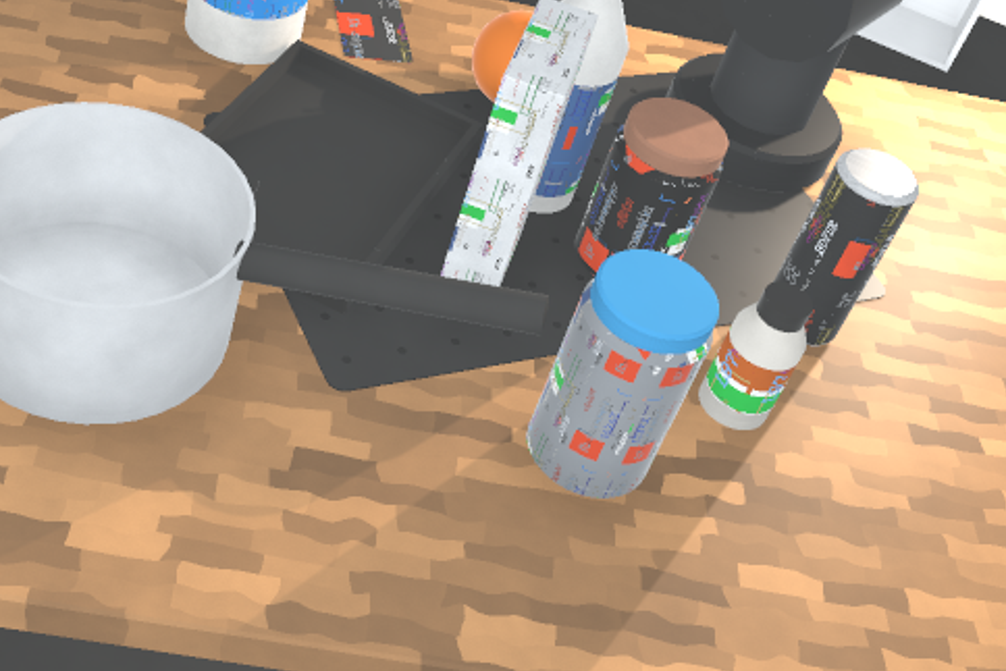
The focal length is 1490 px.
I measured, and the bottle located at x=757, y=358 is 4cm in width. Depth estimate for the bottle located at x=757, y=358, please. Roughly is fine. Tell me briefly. 83cm from the camera.
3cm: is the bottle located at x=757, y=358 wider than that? Yes.
